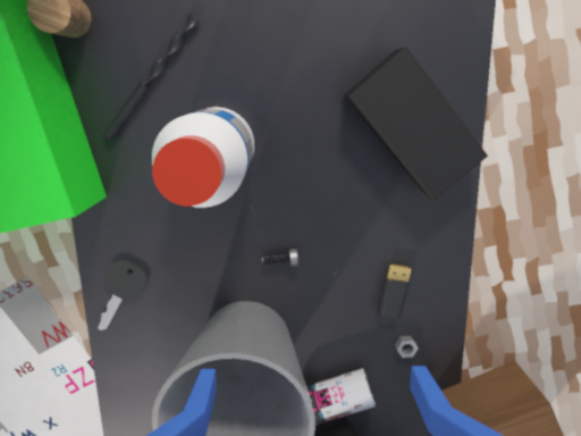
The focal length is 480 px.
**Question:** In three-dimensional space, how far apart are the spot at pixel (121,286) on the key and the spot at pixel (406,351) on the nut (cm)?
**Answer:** 20.2

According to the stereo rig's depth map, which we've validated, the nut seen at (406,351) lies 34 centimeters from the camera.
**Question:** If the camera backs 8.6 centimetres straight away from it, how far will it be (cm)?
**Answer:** 42.6

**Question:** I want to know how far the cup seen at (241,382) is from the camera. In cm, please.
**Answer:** 33.9

